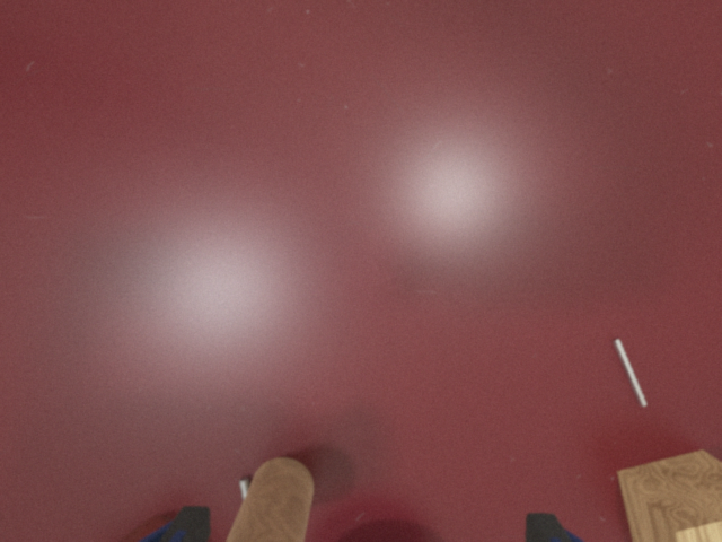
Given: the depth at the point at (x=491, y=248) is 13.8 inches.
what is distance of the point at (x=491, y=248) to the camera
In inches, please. 13.8
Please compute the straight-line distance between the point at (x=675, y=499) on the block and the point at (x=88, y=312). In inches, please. 18.5
